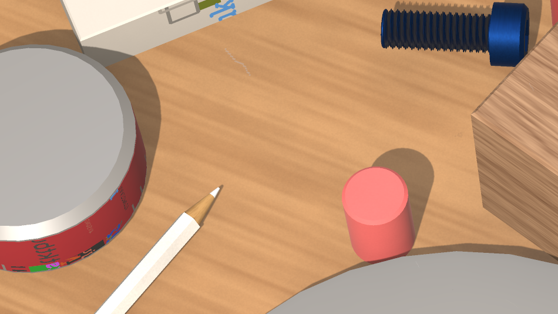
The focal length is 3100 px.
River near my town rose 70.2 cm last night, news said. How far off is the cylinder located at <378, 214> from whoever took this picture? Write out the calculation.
Physical size ≈ 2.4 cm
Endpoints: (346, 220), (410, 207)
Size in pixels = √((410 − 346)² + (220 − 207)²) = 65 px
Distance = focal length × physical size ÷ size in pixels = 3100 × 2.4 ÷ 65 = 114.5 cm
